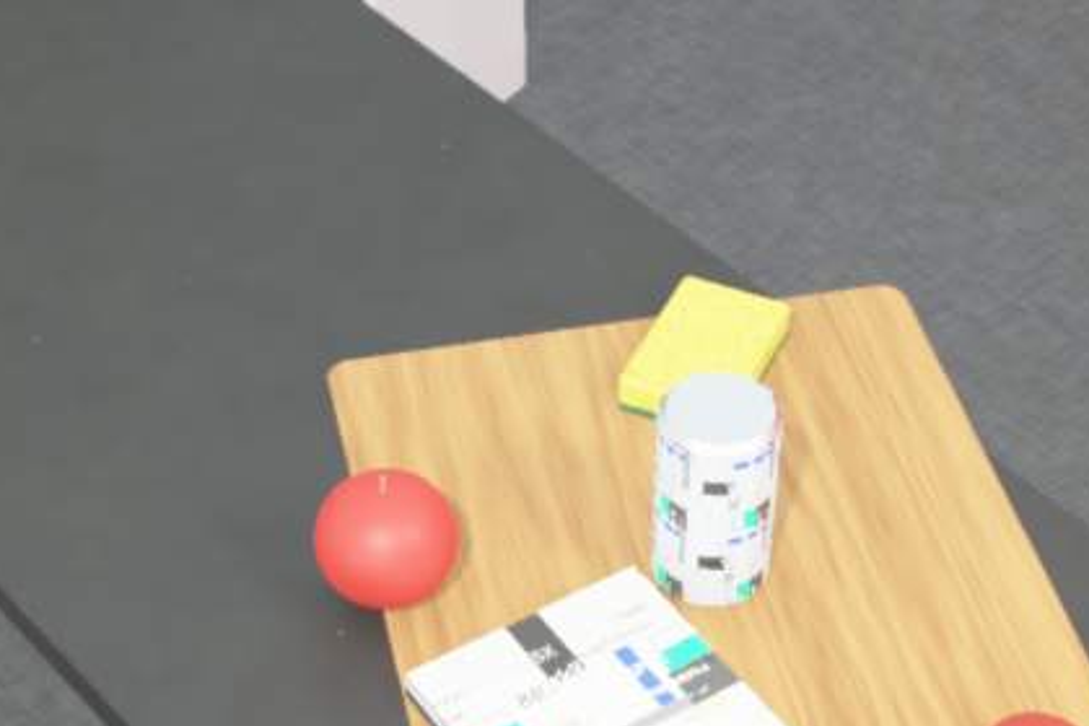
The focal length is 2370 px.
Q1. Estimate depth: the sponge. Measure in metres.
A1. 1.43

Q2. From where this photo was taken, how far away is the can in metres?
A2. 1.25

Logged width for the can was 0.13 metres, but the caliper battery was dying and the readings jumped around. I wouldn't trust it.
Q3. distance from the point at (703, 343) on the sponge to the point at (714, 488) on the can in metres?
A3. 0.21

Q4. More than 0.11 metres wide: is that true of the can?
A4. No

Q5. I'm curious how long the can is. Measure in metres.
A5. 0.13

